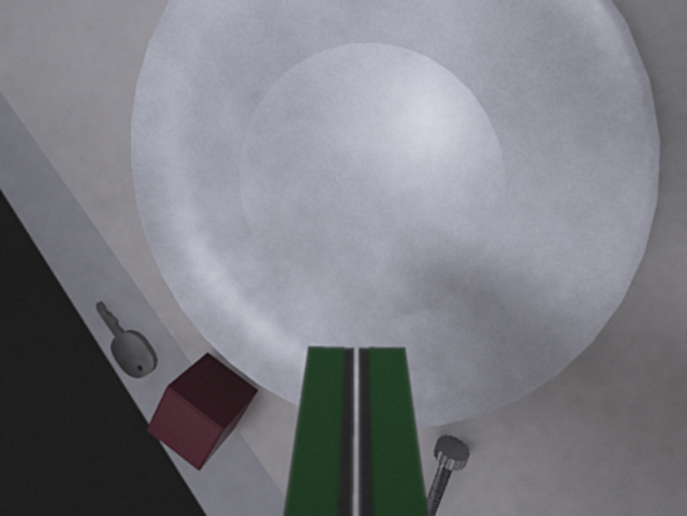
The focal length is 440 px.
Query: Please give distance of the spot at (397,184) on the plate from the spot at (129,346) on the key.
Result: Around 17 centimeters, point to point.
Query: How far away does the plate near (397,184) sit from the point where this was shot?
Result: It's 16 centimeters away.
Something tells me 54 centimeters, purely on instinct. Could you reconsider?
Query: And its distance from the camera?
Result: The camera is 16 centimeters from the plate near (397,184).
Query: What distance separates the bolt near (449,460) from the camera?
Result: Depth: 18 centimeters.
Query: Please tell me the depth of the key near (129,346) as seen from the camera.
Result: 24 centimeters, roughly.
